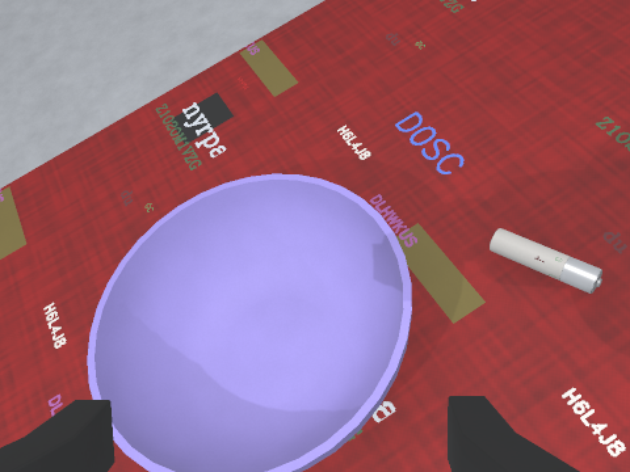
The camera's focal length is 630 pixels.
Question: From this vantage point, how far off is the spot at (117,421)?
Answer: 0.229 m

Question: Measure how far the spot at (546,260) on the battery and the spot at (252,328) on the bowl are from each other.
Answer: 0.126 m

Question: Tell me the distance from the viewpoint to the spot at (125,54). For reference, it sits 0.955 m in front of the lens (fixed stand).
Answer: 0.955 m

